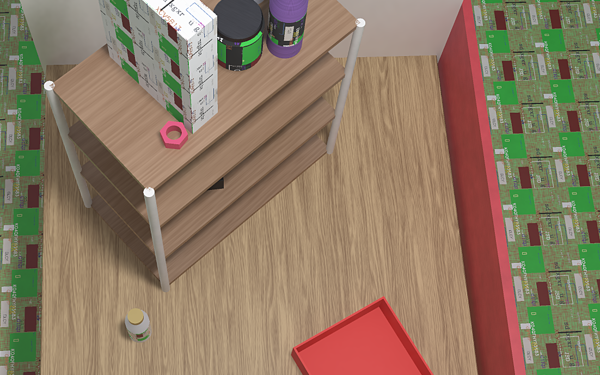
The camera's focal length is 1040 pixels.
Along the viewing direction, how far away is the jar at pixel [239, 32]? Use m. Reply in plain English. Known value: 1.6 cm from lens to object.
Roughly 1.62 m. The 1.6 cm figure must have the wrong number or unit.

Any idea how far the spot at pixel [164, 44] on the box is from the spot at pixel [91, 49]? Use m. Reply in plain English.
Roughly 0.83 m in a straight line.

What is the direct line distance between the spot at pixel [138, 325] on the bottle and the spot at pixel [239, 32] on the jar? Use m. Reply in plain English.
roughly 0.66 m

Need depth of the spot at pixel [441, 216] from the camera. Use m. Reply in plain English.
The depth is 2.23 m.

